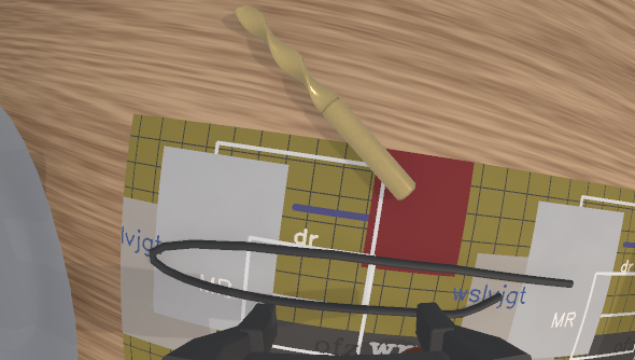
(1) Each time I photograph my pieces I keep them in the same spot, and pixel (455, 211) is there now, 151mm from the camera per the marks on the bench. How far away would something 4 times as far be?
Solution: It works out to 604mm.
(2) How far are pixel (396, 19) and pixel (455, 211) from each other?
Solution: Going straight from pixel (396, 19) to pixel (455, 211) covers 90mm.
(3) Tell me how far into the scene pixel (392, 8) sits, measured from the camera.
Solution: The distance between the lens and pixel (392, 8) is 149mm.
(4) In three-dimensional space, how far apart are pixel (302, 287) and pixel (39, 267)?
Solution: Taking depth into account, pixel (302, 287) and pixel (39, 267) are 154mm apart.
